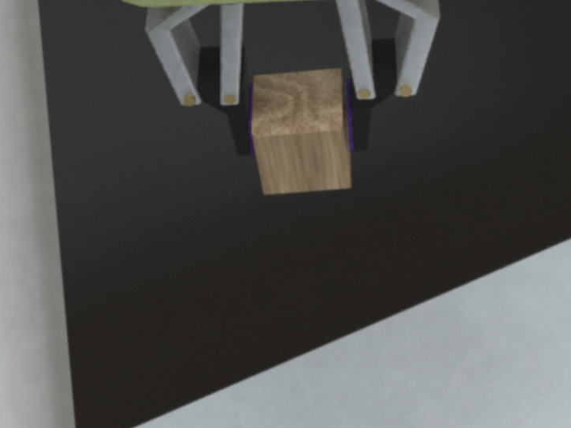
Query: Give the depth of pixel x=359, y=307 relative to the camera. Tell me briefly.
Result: It's 998 mm away.
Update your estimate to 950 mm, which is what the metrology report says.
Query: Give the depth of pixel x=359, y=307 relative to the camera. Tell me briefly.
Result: The depth is 950 mm.
